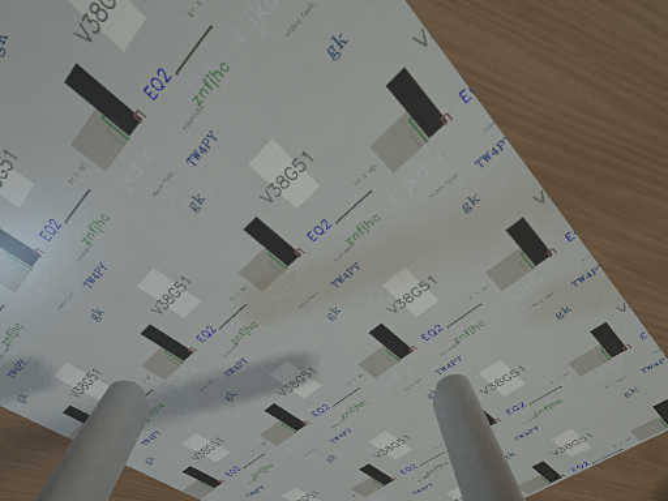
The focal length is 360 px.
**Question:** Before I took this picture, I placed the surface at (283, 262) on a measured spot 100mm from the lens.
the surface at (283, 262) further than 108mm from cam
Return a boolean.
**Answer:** False

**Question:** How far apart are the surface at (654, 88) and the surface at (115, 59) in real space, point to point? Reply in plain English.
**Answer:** Straight line: 118mm.

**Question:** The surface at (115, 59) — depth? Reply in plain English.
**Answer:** The depth is 76mm.

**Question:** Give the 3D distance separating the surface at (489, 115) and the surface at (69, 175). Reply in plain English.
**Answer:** 100mm

